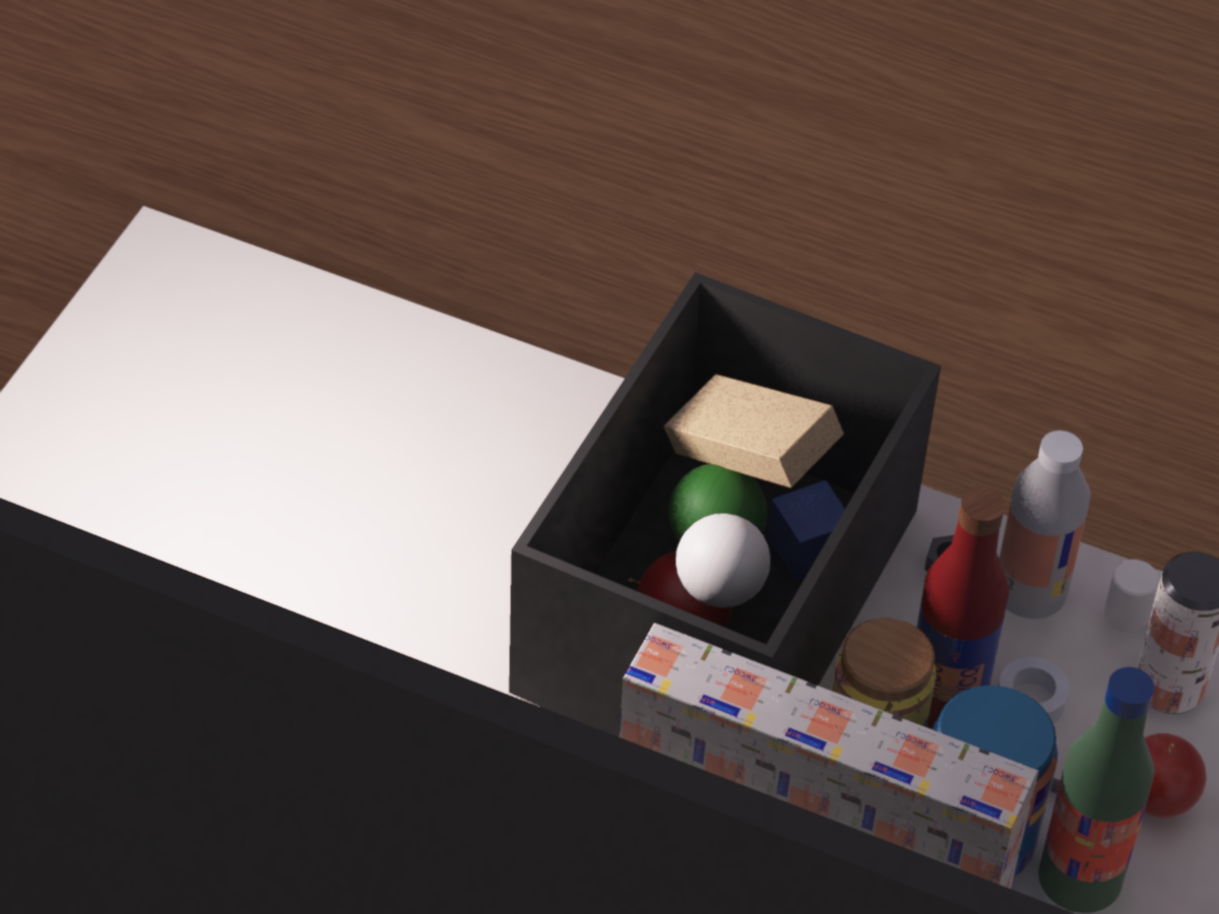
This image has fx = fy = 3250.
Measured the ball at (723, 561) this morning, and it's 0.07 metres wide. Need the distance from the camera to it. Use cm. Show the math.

True size = 7.0 cm, as given
Edges: (677, 560), (769, 560)
Size in the image = 769 - 677 = 92 px
Distance from the camera = focal length · true size / size in the image = 3250 · 7.0 / 92 = 247.3 cm
